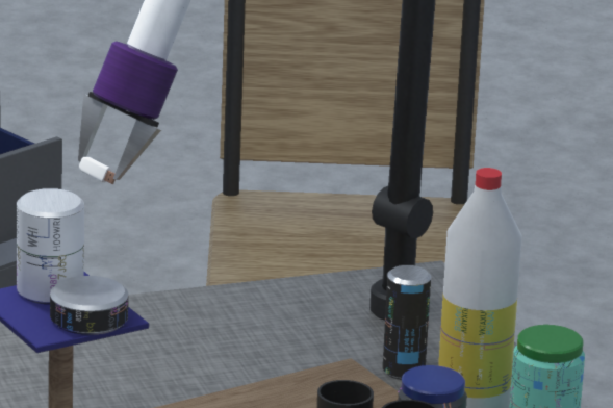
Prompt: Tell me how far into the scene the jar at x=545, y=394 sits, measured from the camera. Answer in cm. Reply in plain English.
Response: The camera depth at the jar at x=545, y=394 is 372 centimeters.

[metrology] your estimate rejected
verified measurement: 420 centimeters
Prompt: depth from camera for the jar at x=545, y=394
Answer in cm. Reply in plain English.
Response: The camera is separated from the jar at x=545, y=394 by 420 centimeters.

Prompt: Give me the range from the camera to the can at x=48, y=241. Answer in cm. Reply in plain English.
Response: In camera coordinates, the can at x=48, y=241 has a depth of 396 centimeters.

